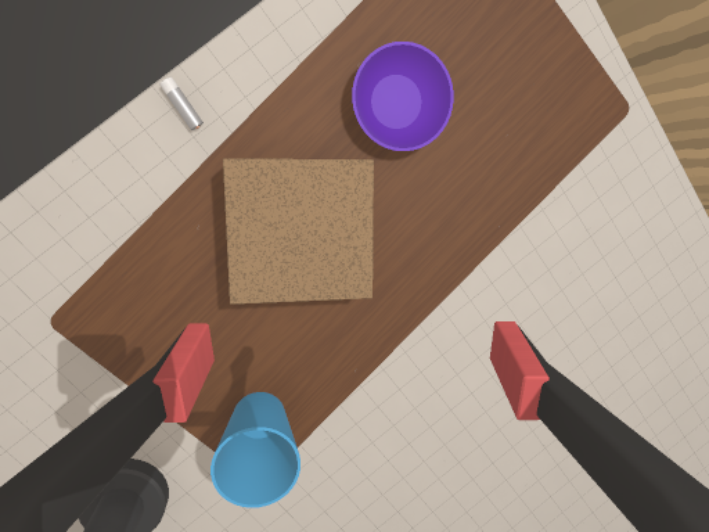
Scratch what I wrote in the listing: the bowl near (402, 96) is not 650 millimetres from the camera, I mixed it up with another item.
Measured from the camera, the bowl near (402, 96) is 493 millimetres away.
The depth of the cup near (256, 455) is 507 millimetres.
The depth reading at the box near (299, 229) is 437 millimetres.
